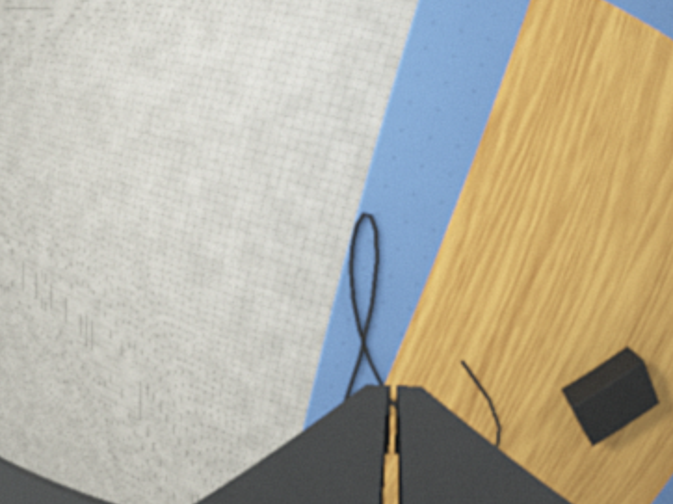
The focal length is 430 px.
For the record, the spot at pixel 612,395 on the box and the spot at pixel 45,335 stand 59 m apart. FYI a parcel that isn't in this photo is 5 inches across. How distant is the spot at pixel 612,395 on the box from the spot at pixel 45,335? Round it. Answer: That 59 m doesn't fit this picture. I'd estimate 59 inches.
